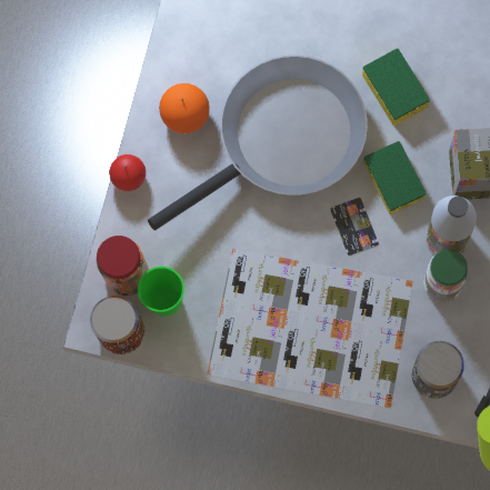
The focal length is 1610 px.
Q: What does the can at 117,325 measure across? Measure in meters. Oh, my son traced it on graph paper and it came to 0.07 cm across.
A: It looks closer to 0.07 metres, so I'd double-check that 0.07 cm.
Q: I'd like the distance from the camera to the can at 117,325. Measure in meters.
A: 2.48 metres, roughly.
